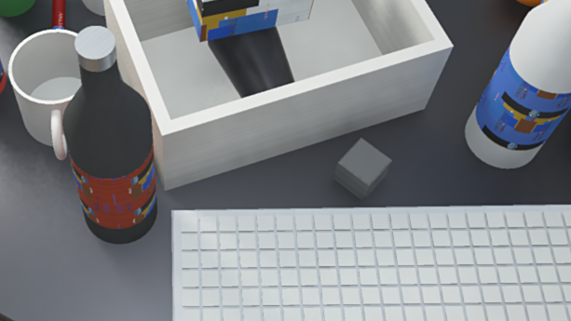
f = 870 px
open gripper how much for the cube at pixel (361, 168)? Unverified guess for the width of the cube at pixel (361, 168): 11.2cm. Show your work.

Distance ≈ 87.4 cm
Edges: (344, 155), (379, 182)
Apparent span = √((379 − 344)² + (182 − 155)²) = 44 px
Actual span = distance × apparent span / focal length = 87.4 × 44 / 870 = 4.4 cm
